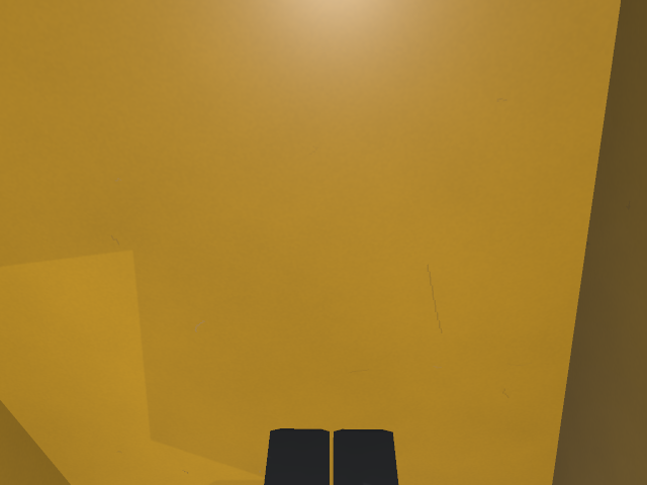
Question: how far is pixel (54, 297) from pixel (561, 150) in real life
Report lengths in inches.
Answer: Approx. 4 inches.

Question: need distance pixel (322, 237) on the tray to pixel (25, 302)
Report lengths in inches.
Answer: Approx. 3 inches.

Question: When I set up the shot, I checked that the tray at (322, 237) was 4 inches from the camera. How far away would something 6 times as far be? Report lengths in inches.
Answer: 24 inches.

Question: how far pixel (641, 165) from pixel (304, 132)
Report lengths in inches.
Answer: Approx. 2 inches.

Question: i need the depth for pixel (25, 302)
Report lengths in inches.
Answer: Approx. 5 inches.

